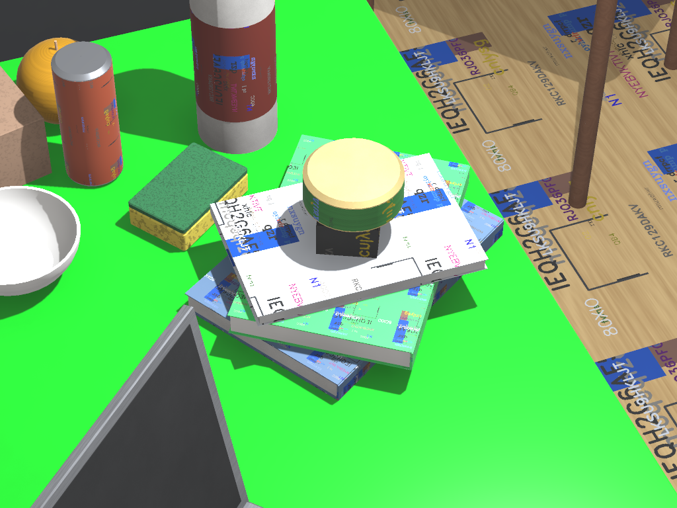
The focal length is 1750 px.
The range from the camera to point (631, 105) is 2.86m.
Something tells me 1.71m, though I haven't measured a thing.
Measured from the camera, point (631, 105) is 2.86m away.
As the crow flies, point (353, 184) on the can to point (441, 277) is 0.11m.
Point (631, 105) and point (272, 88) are 1.36m apart.
